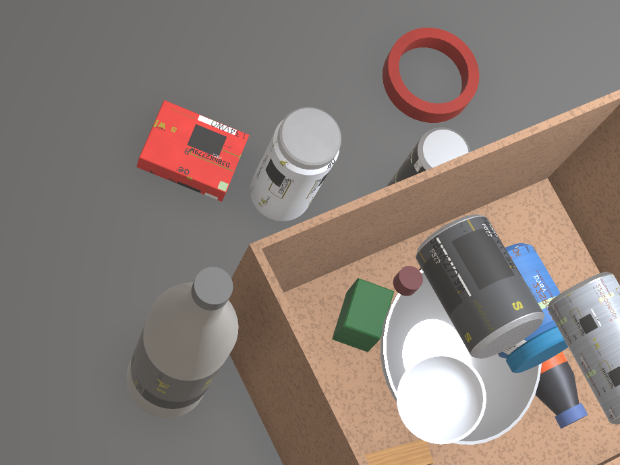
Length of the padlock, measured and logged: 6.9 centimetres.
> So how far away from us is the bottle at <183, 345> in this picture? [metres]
Roughly 1.22 m from the viewpoint.
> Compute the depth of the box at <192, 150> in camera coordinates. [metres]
1.48 m, roughly.
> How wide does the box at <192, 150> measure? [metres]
It's about 0.09 m across.
